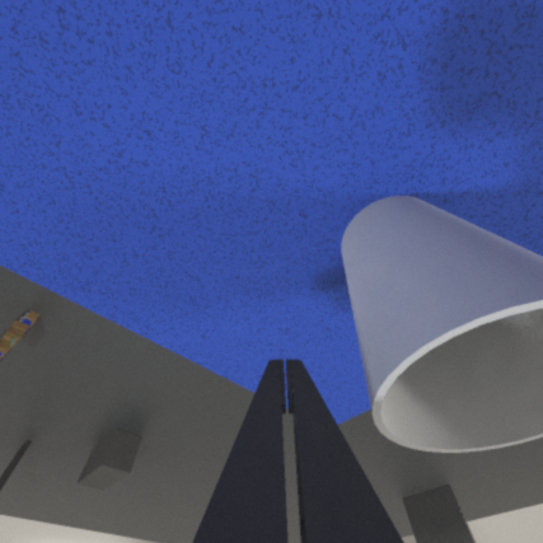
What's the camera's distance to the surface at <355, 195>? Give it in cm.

16.2 cm

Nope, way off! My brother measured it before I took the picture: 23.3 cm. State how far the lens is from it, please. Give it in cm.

23.3 cm

